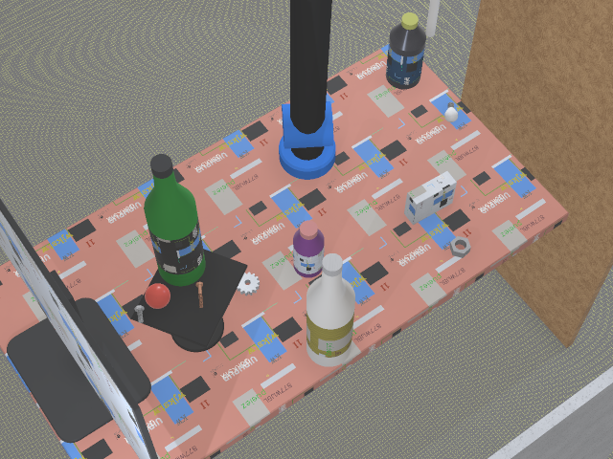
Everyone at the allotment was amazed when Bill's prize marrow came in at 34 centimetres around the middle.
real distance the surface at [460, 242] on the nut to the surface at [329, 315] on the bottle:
38 centimetres
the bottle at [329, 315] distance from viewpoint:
171 centimetres
